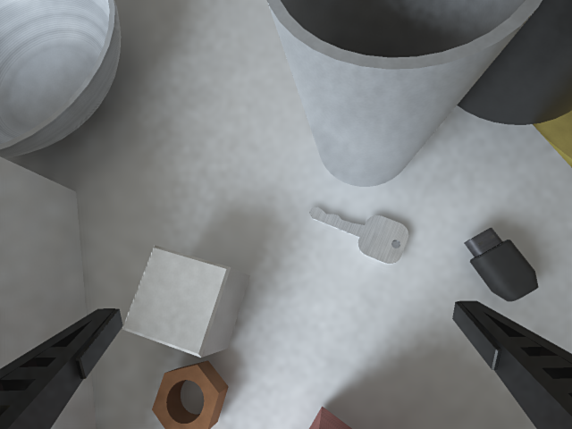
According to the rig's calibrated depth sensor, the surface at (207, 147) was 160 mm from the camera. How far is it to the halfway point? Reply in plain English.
That would be 80 mm.
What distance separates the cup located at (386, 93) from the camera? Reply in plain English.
70 mm.
